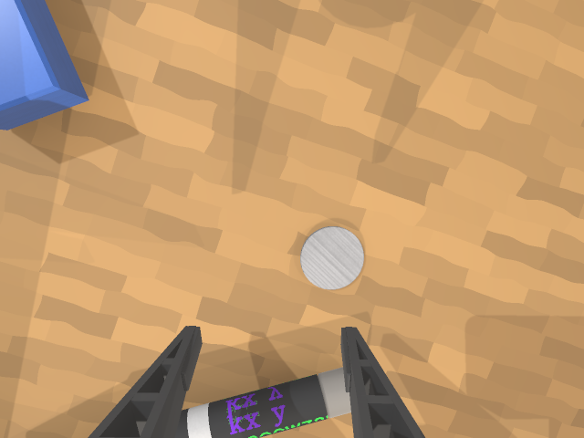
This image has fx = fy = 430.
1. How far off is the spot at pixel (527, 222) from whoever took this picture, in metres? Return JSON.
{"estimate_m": 0.17}
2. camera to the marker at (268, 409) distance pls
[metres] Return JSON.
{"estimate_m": 0.15}
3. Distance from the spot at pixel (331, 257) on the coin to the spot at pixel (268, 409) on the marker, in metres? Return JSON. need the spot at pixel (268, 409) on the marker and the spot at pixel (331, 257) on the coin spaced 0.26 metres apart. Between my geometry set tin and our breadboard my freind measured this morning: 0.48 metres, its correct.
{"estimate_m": 0.06}
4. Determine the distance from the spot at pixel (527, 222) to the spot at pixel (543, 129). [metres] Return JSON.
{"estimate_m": 0.04}
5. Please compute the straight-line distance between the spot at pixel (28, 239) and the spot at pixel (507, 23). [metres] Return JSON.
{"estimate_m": 0.19}
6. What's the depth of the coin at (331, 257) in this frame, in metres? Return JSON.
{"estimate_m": 0.16}
